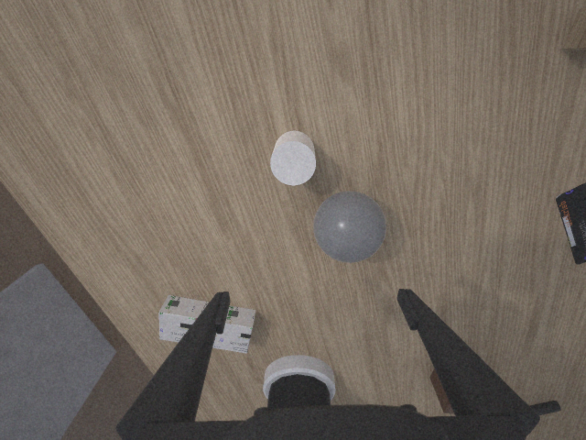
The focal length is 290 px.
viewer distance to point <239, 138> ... 227 millimeters
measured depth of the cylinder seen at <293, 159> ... 201 millimeters
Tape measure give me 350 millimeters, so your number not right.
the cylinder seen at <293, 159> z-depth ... 350 millimeters
